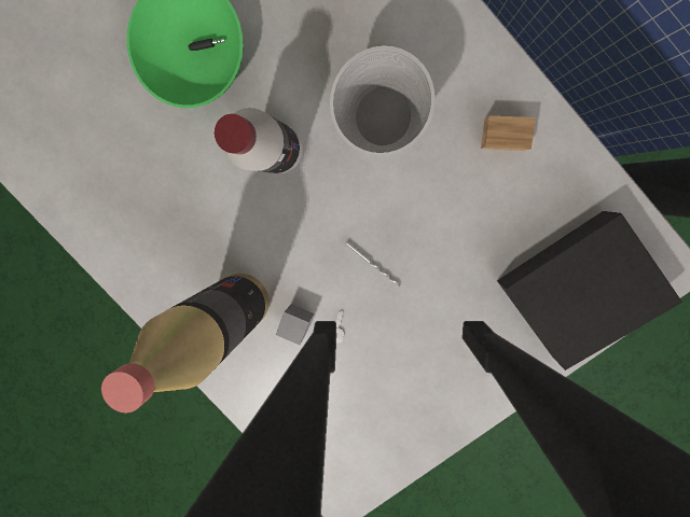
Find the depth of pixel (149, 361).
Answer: 0.28 m.
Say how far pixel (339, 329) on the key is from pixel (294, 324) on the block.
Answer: That's roughly 0.06 m.
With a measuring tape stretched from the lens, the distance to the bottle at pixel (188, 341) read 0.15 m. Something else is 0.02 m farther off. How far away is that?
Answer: That comes to 0.17 m.
